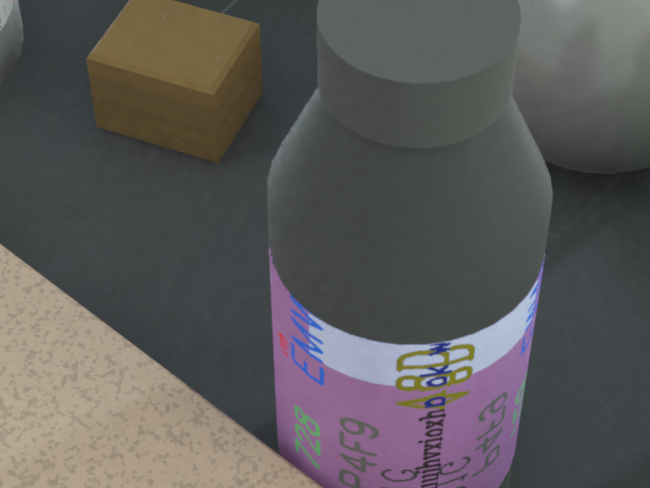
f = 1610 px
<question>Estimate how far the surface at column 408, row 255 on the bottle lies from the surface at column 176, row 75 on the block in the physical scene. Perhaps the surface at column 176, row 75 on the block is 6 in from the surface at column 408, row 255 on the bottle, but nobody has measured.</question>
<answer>5.4 in</answer>
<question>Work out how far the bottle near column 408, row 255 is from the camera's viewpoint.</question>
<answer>9.7 in</answer>
